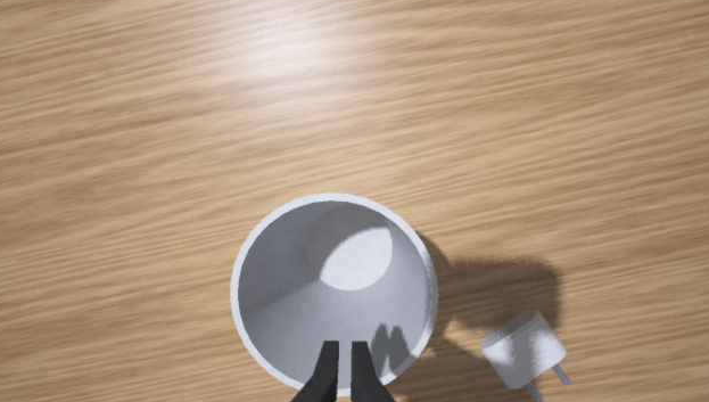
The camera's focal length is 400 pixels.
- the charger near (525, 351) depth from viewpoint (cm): 22.1
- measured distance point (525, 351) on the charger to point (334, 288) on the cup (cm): 11.3
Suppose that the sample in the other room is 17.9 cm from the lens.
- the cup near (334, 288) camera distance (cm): 23.6
